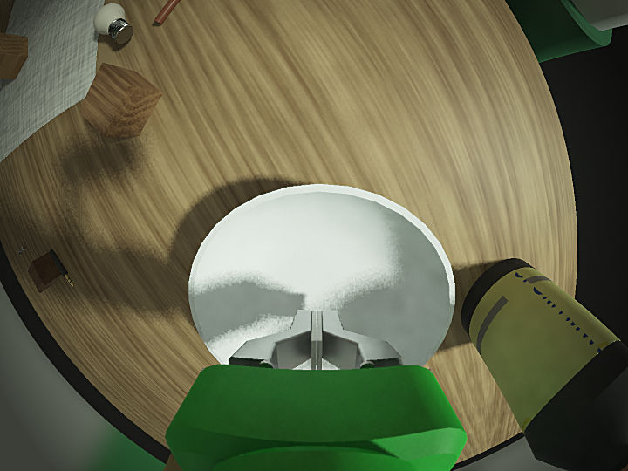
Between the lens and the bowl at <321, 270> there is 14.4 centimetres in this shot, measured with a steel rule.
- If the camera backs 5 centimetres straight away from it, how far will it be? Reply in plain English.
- Going by the figure you gave, it's 19.4 centimetres.
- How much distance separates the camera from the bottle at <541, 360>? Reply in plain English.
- 7.4 centimetres from the camera.
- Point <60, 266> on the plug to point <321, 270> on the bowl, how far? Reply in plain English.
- I get 25.2 centimetres.
